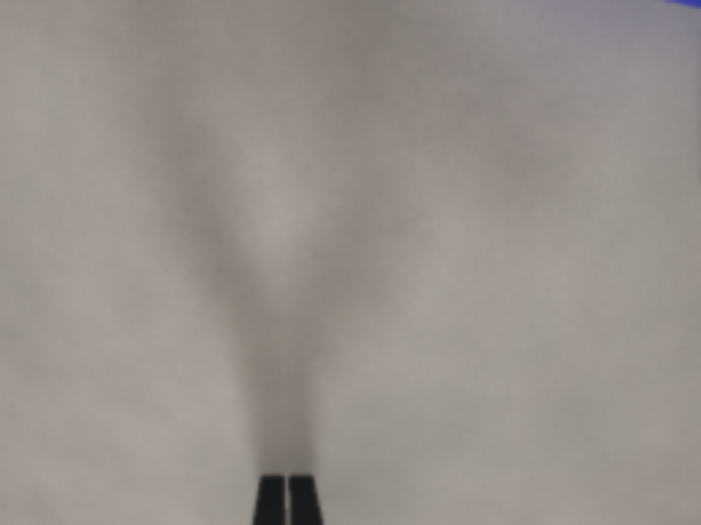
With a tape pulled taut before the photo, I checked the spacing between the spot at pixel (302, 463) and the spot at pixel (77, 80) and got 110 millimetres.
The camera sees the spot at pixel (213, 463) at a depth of 155 millimetres.
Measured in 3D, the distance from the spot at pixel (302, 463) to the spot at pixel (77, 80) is 110 millimetres.
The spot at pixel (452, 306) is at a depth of 123 millimetres.
